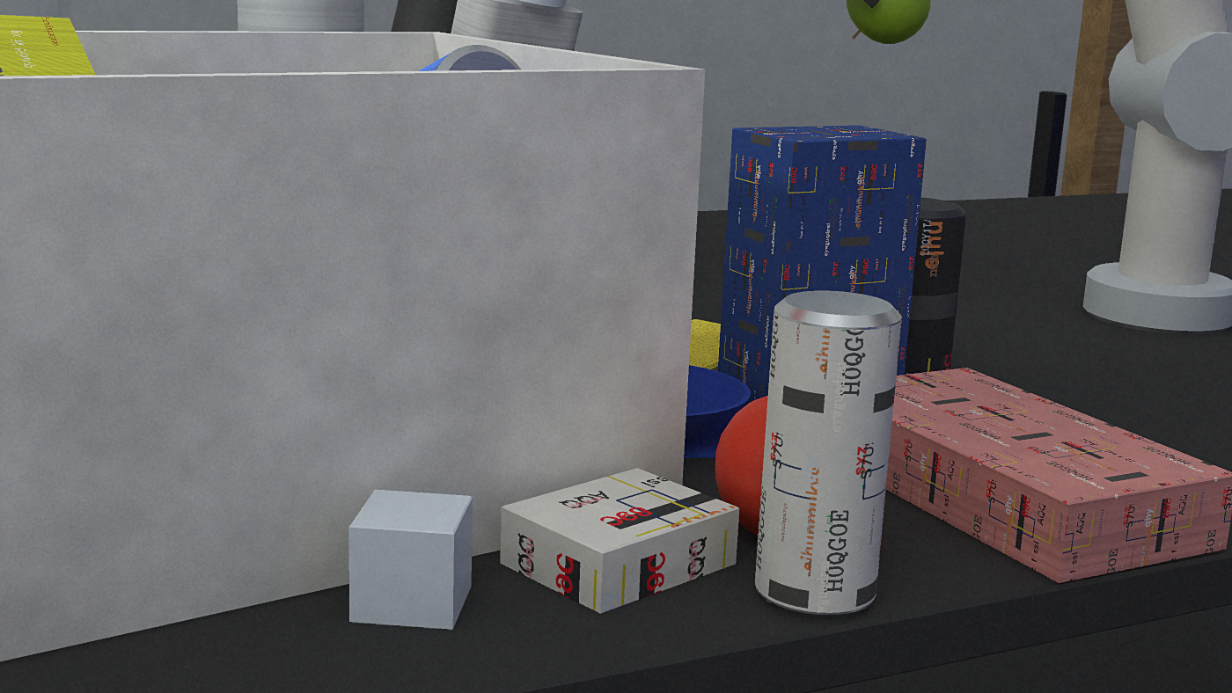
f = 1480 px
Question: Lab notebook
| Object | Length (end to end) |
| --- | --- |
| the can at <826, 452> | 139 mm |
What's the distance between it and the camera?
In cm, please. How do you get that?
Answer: Actual size ≈ 13.9 cm (as stated)
Opposite edges: (809, 617), (839, 291)
Apparent size = √((839 - 809)² + (617 - 291)²) = 327 px
Depth = focal length · actual size / apparent size = 1480 · 13.9 / 327 = 62.9 cm
